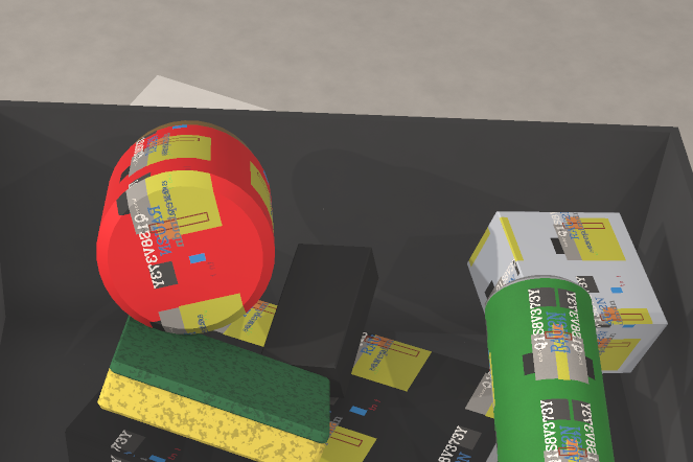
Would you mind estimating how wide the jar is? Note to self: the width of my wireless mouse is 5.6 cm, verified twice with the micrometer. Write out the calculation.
Distance from the camera ≈ 73.5 cm
Endpoints: (99, 227), (273, 227)
Size in pixels = 273 − 99 = 174 px
Focal length ≈ 1500 px
True size = distance from the camera × size in pixels / focal length = 73.5 × 174 / 1500 = 8.5 cm
